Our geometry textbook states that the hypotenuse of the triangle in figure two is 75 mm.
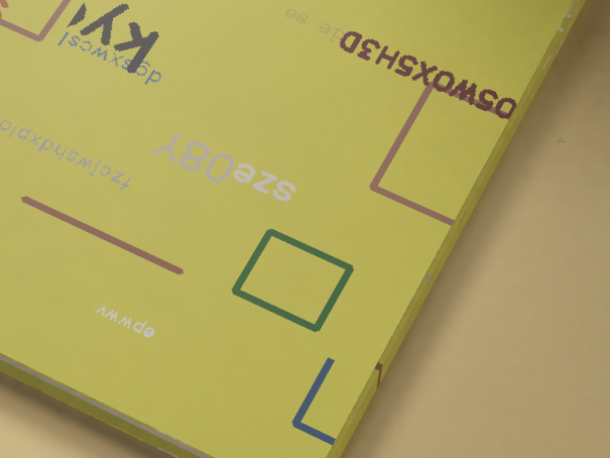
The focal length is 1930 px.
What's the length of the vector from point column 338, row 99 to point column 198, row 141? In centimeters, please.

3.3

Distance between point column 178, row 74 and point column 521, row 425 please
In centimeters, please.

10.8

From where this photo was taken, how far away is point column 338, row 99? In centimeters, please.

42.7

